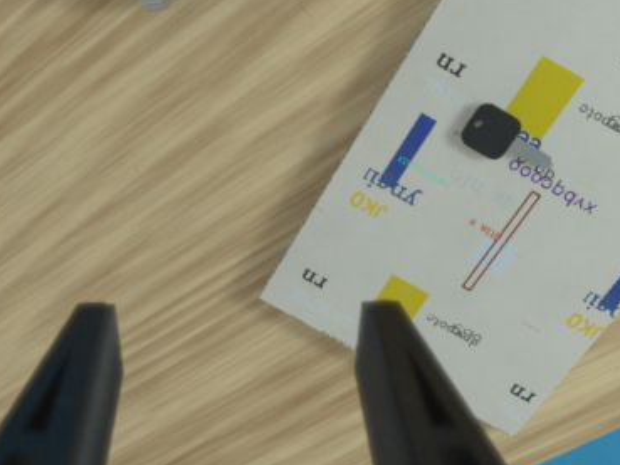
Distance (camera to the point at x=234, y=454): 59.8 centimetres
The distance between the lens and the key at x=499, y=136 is 47.4 centimetres.
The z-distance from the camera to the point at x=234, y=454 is 59.8 centimetres.
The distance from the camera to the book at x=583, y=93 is 46.6 centimetres.
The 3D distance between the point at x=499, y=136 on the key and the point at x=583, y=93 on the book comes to 5.6 centimetres.
